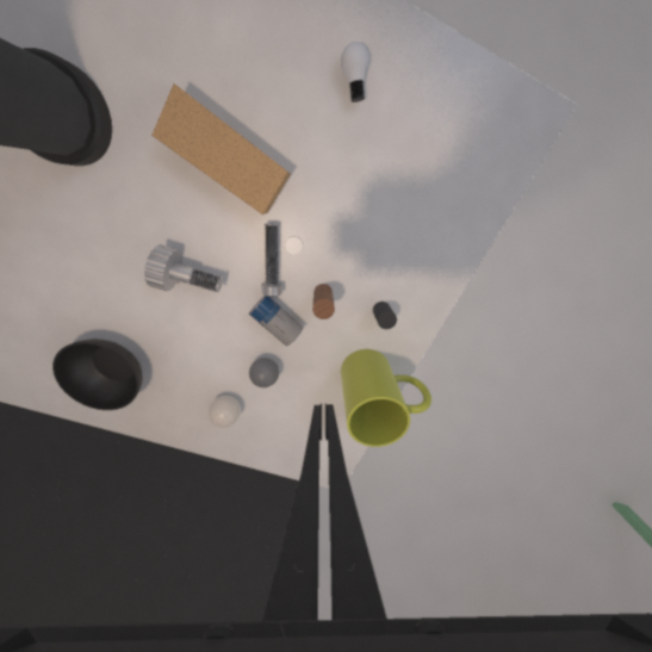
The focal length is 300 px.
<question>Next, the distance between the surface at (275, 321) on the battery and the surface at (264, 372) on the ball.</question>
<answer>Approximately 70 mm</answer>
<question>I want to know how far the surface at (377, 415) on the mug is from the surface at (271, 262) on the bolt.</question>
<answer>Approximately 228 mm</answer>
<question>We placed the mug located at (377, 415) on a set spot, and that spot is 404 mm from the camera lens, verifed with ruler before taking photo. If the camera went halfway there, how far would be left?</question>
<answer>202 mm</answer>
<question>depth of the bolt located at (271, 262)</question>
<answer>Approximately 359 mm</answer>
